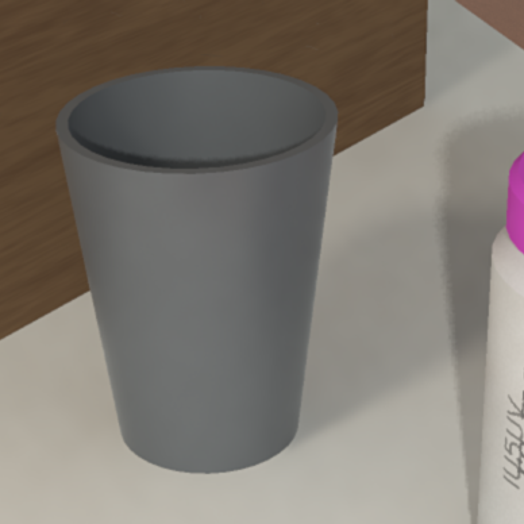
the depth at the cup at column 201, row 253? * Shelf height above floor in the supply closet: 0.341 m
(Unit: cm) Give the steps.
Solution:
Actual size ≈ 6.0 cm
Endpoints: (90, 292), (320, 243)
Apparent size = √((320 − 90)² + (292 − 243)²) = 235 px
Focal length ≈ 1660 px
Distance from the camera = focal length × actual size / apparent size = 1660 × 6.0 / 235 = 42.4 cm
